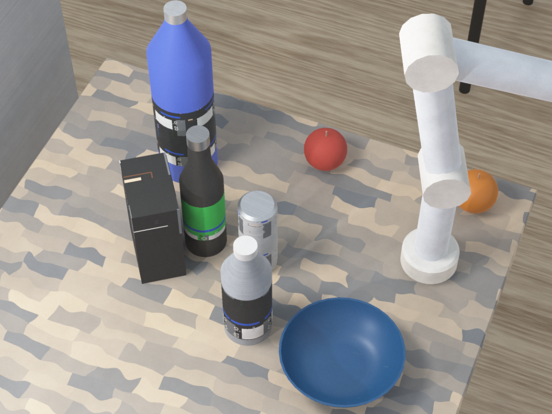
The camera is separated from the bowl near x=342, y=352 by 1.6 m.
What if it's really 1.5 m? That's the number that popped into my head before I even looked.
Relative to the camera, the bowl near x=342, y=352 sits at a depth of 1.6 m.
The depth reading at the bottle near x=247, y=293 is 1.51 m.
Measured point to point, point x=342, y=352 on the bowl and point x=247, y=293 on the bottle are 0.18 m apart.
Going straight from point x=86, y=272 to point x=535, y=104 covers 1.63 m.
